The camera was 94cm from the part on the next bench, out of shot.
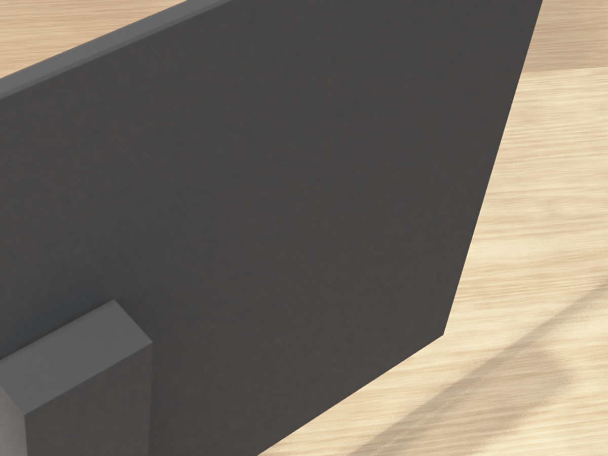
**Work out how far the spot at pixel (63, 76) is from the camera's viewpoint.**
Maybe 41.4cm.

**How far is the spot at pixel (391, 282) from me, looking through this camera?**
67.2cm.

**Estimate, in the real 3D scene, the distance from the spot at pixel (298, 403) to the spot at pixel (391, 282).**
Around 8cm, point to point.

